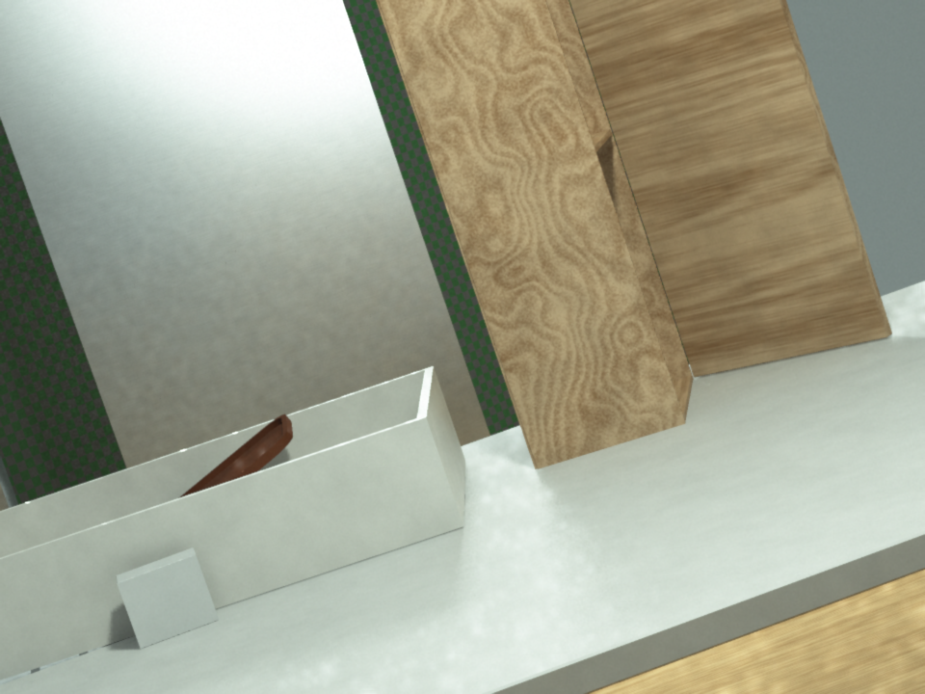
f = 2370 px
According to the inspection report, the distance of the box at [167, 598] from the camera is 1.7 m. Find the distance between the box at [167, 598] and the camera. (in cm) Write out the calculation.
Distance from the camera ≈ 170.0 cm (from the question)
There's nothing to calculate: the depth is 170.0 cm.
